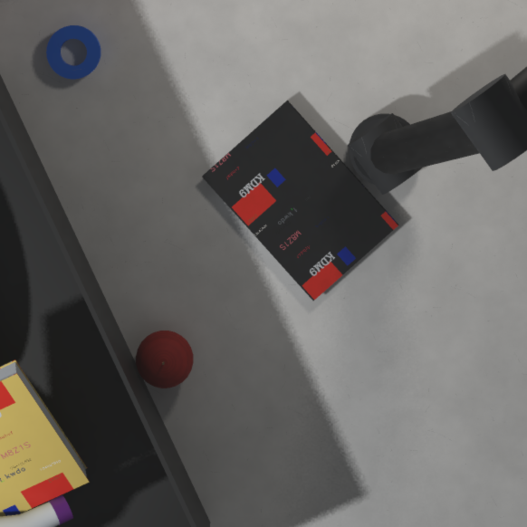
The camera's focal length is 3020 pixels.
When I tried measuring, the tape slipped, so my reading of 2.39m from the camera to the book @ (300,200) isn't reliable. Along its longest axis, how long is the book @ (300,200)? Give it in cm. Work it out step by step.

Distance from the camera ≈ 354.8 cm
Edges: (244, 138), (356, 263)
Size in the image = √((356 − 244)² + (263 − 138)²) = 168 px
Actual size = distance from the camera × size in the image ÷ focal length = 354.8 × 168 ÷ 3020 = 19.7 cm
